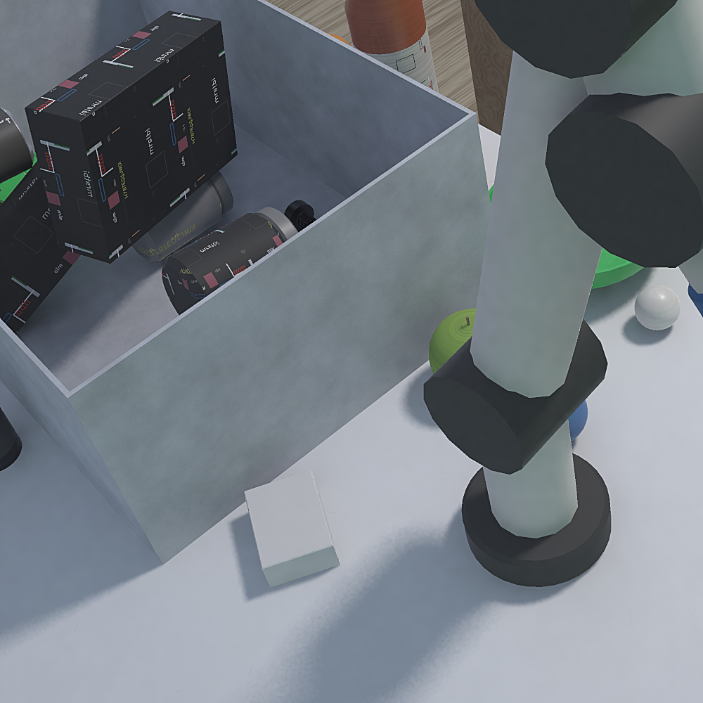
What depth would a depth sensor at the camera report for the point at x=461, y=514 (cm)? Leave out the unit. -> 100.5
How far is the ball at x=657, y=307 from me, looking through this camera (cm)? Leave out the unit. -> 106.7
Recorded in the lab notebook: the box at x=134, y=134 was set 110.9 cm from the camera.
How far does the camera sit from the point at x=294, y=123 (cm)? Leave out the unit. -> 129.2
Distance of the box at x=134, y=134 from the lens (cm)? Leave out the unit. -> 110.9
